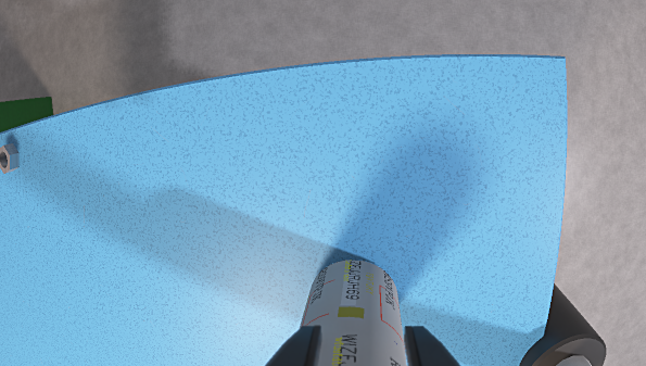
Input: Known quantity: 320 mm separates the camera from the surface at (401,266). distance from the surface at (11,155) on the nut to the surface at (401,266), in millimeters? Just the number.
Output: 480
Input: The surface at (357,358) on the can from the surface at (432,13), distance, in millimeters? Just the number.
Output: 1427
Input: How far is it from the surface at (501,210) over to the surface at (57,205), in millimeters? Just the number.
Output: 489
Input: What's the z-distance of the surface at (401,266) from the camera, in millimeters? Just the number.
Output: 320
